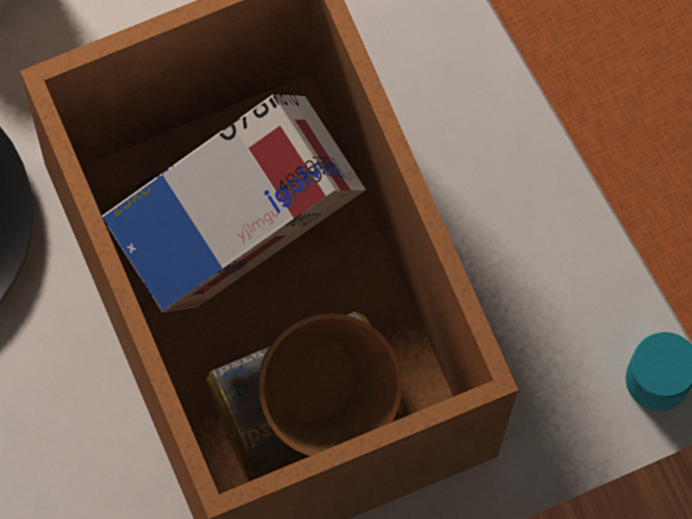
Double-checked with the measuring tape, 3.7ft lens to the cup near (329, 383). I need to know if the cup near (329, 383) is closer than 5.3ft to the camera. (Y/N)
Y

